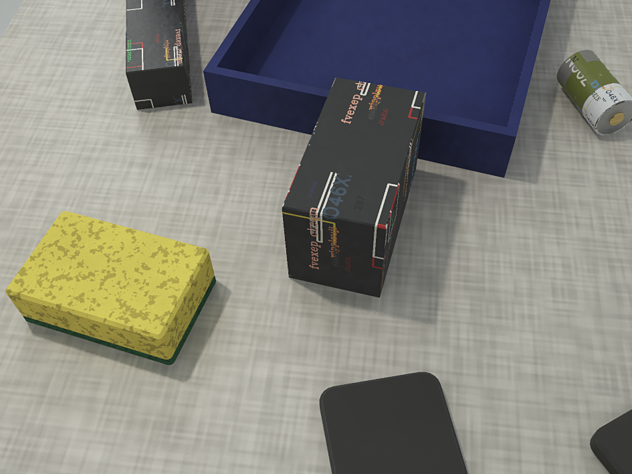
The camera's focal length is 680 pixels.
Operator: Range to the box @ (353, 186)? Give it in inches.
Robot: 15.6
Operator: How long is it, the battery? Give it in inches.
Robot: 2.7
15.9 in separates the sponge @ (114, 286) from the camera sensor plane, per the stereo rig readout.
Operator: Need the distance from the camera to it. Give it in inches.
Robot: 15.9
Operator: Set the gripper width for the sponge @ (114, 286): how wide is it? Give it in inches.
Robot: 2.9
